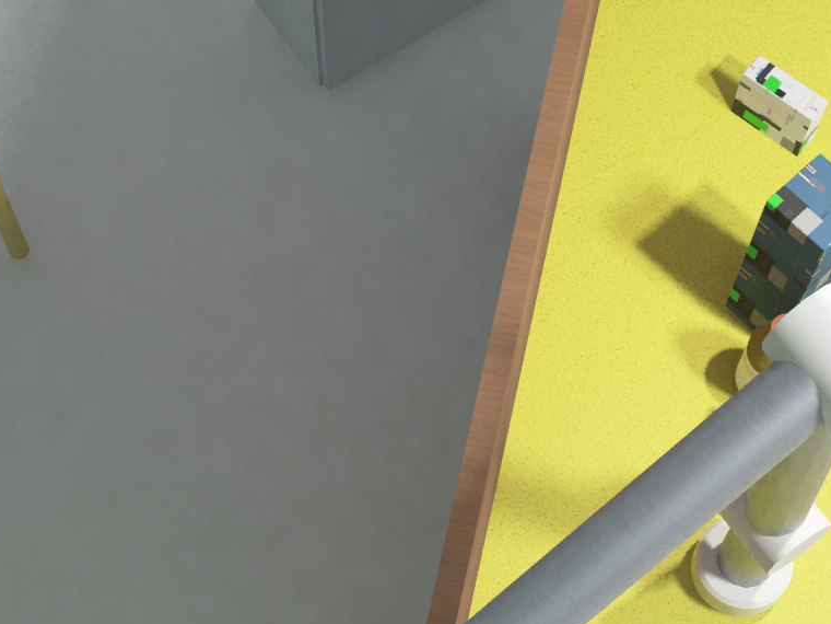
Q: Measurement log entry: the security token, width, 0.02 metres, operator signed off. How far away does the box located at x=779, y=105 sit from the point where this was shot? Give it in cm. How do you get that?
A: Actual size ~ 8.8 cm
Opposite edges: (741, 80), (815, 131)
Size in the image = sqrt((815 - 741)**2 + (131 - 80)**2) = 90 px
Focal length ~ 1780 px
Depth = focal length * actual size / size in the image = 1780 * 8.8 / 90 = 174.0 cm
